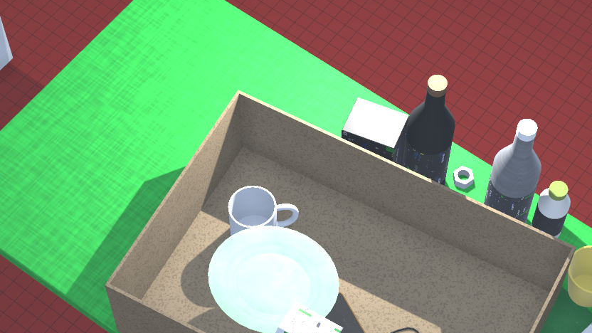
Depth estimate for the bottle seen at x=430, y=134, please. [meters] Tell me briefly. Looks like 2.23 m.
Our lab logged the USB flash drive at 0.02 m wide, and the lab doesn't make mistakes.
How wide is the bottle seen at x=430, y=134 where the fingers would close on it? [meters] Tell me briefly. Something like 0.07 m.
